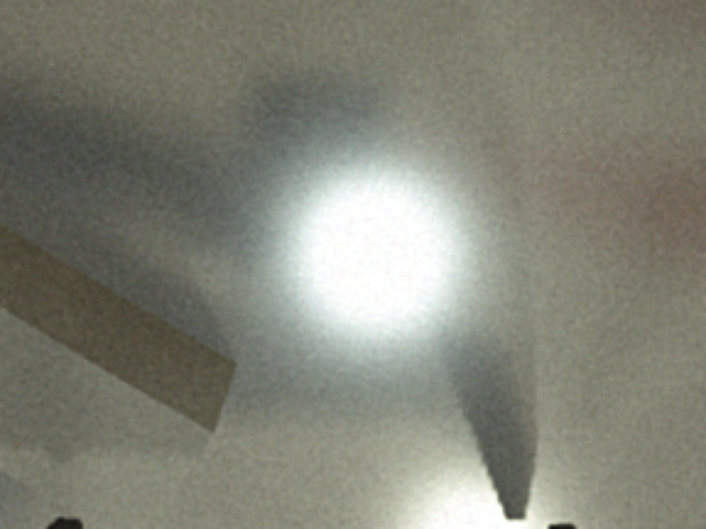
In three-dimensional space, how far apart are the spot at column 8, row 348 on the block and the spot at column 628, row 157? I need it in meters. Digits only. 0.107
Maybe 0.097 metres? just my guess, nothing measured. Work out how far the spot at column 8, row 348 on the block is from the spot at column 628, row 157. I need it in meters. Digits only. 0.107
